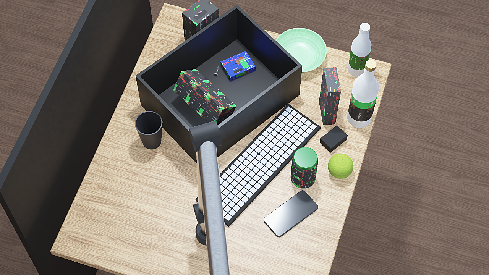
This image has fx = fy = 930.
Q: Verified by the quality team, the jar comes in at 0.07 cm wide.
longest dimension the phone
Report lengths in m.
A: 0.16 meters.
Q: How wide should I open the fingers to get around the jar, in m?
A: It looks closer to 0.07 meters, so I'd double-check that 0.07 cm.
